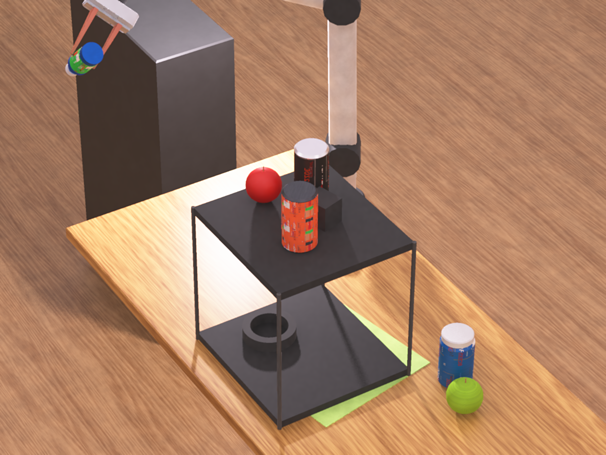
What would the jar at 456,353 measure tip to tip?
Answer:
11 cm, roughly.
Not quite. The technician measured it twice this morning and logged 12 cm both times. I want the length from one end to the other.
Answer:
Based on your figure, 12 cm.
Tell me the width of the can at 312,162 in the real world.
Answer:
7 cm wide.
